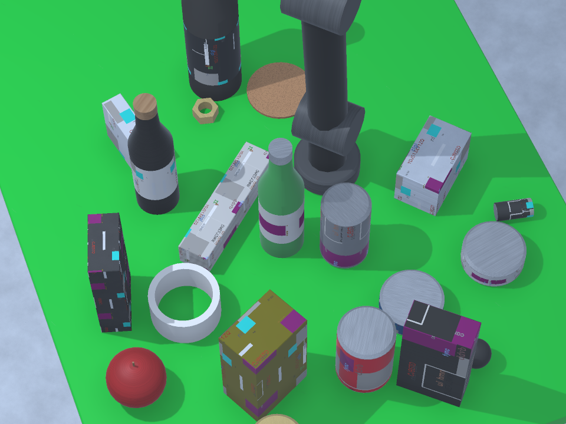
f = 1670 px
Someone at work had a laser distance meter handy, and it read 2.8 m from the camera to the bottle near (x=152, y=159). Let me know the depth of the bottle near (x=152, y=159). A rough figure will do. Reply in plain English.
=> In camera coordinates, the bottle near (x=152, y=159) has a depth of 2.8 m.
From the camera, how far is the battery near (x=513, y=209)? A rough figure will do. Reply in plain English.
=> Measured from the camera, the battery near (x=513, y=209) is 2.9 m away.
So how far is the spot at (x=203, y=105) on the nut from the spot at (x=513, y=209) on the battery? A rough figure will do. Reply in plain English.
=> The 3D distance between the spot at (x=203, y=105) on the nut and the spot at (x=513, y=209) on the battery comes to 0.6 m.
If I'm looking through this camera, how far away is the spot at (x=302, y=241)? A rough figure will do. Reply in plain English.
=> The z-distance from the camera to the spot at (x=302, y=241) is 2.9 m.
